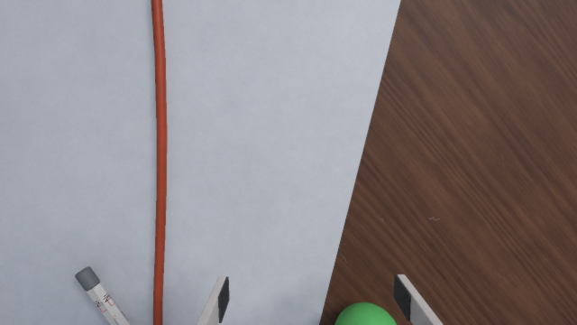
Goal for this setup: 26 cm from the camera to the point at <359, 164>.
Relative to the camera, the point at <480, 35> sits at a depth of 18 cm.
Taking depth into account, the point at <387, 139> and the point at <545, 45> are 11 cm apart.
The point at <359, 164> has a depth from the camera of 20 cm.
